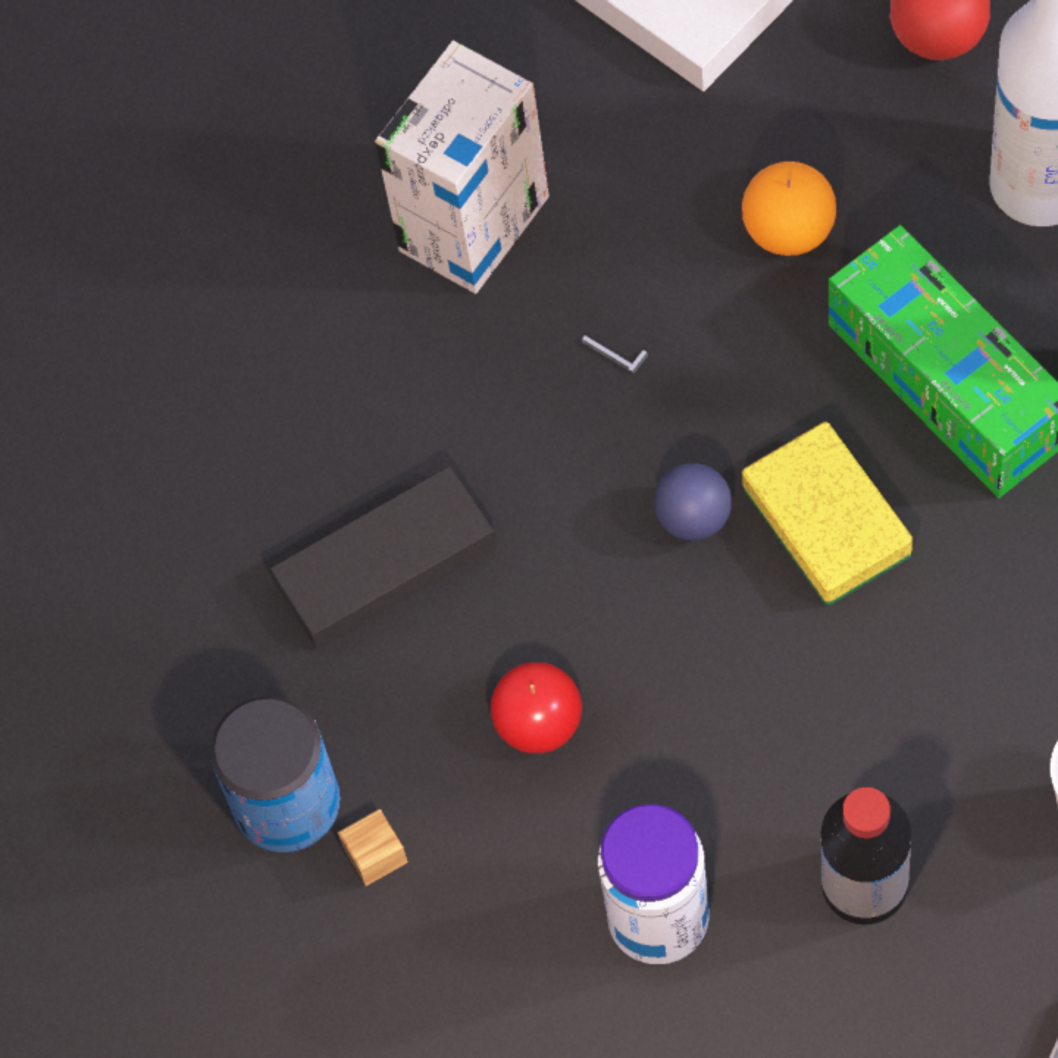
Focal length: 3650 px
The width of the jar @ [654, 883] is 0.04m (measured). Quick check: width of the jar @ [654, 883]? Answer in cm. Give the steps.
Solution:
True size = 4.0 cm (from the question)
Answer: 4.0 cm
